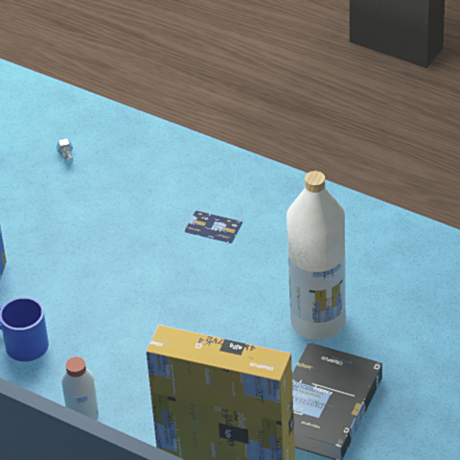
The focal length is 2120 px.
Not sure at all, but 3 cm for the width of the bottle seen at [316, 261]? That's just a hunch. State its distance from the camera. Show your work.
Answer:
Physical span ~ 8.5 cm
Endpoints: (288, 256), (344, 255)
Apparent span = sqrt((344 - 288)**2 + (256 - 255)**2) = 56 px
Distance = focal length * physical span / apparent span = 2120 * 8.5 / 56 = 321.8 cm
